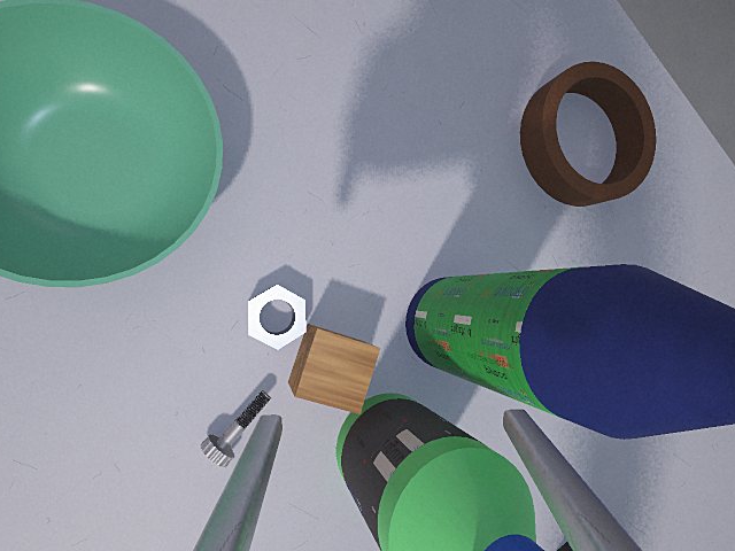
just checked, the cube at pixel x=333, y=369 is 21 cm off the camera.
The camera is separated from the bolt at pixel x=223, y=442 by 21.5 cm.
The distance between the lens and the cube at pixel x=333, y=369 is 21 cm.
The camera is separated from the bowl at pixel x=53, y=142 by 20.6 cm.
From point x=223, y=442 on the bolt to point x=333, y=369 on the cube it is 6.9 cm.
